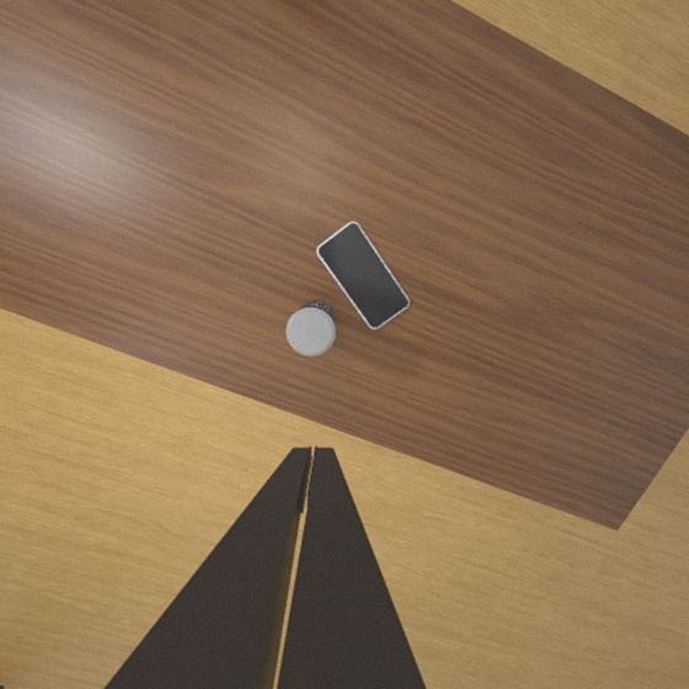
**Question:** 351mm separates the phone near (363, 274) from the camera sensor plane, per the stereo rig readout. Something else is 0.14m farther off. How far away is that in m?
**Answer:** 0.491m

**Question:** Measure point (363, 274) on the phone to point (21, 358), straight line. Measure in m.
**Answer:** about 1.143m

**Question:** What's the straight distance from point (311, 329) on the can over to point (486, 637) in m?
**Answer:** about 1.644m

